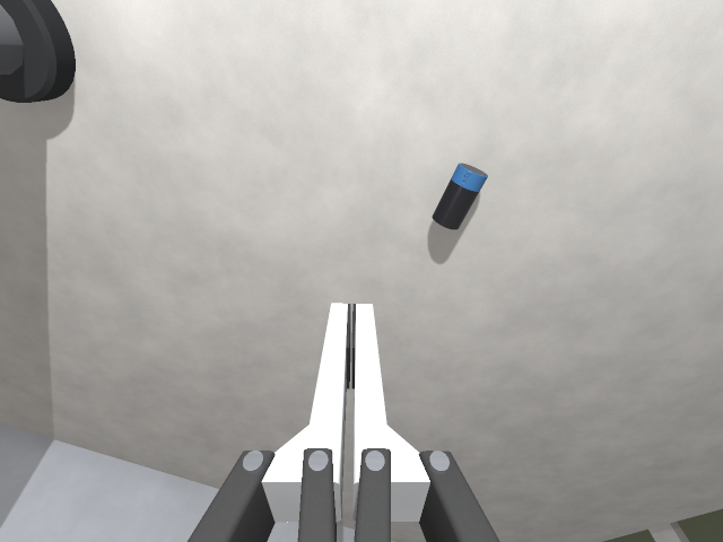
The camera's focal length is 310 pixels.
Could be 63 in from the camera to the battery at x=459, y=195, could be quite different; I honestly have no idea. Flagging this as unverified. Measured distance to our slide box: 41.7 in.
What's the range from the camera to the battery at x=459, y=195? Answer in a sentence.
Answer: The range from the camera to the battery at x=459, y=195 is 10.1 in.
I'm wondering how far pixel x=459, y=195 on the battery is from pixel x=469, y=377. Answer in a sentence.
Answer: From pixel x=459, y=195 on the battery to pixel x=469, y=377 it is 10.7 in.
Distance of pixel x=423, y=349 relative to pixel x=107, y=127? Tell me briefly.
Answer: From pixel x=107, y=127 to pixel x=423, y=349 it is 15.2 in.
